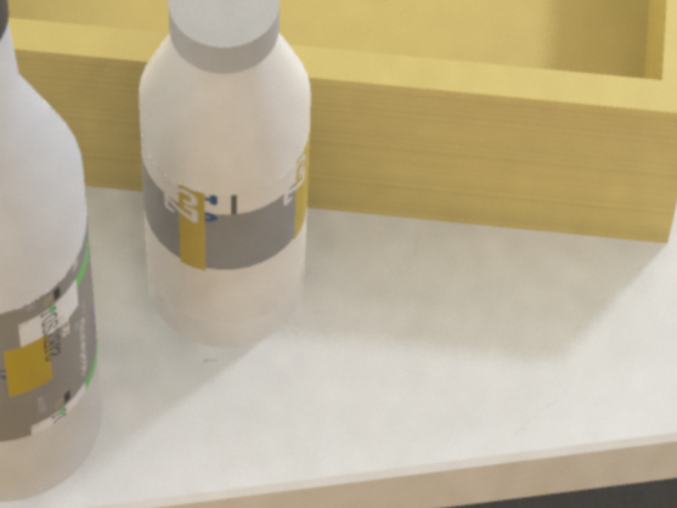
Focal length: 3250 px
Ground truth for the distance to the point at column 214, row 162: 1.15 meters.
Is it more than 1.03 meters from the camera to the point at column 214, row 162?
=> Yes.
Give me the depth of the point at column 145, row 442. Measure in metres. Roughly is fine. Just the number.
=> 1.25
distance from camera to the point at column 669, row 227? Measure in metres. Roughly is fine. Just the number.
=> 1.29
